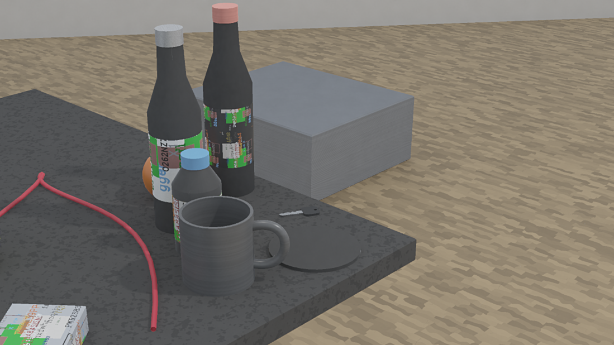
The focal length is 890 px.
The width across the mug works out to 11 centimeters.
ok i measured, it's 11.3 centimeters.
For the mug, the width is 11.3 centimeters.
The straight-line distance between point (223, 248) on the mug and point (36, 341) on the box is 20.7 centimeters.
